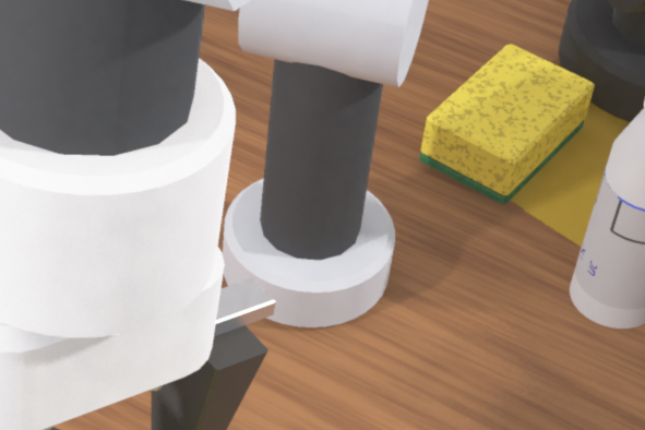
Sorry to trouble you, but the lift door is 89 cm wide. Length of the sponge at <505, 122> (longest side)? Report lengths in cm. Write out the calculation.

Depth ≈ 91.4 cm
Endpoints: (450, 176), (559, 67)
Apparent size = sqrt((559 - 450)^2 + (176 - 67)^2) = 154 px
Focal length ≈ 1590 px
Real size = depth * apparent size / focal length = 91.4 * 154 / 1590 = 8.9 cm
